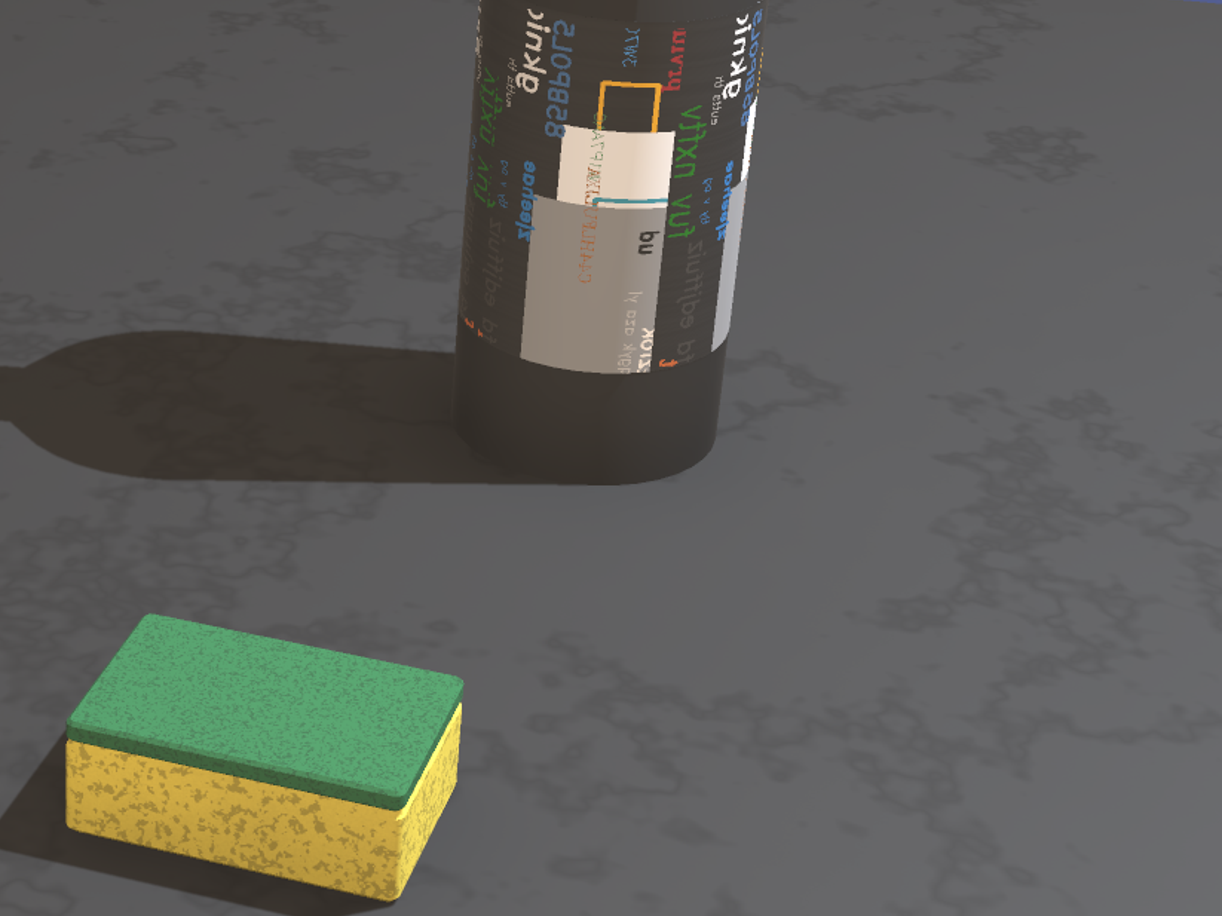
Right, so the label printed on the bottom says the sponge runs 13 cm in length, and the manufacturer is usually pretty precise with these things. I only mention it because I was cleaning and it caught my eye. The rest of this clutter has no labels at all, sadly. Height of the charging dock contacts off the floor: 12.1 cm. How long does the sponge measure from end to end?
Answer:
13 cm.
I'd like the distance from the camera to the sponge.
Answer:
Approximately 94.4 cm.
